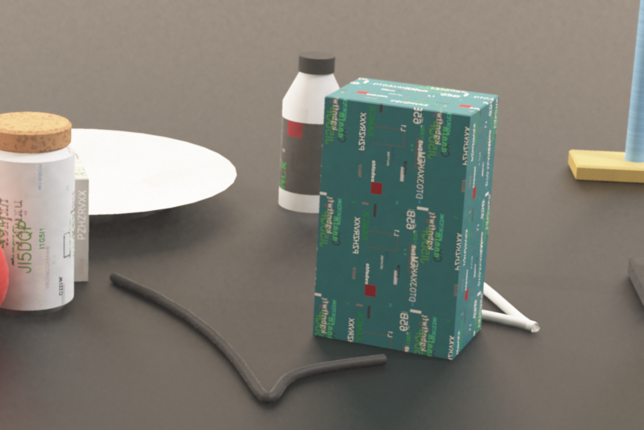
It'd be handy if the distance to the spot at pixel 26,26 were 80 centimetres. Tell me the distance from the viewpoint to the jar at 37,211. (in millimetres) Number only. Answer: 1185
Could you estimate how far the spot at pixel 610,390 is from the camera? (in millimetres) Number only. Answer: 1134
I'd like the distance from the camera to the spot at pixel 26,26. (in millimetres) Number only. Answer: 2172
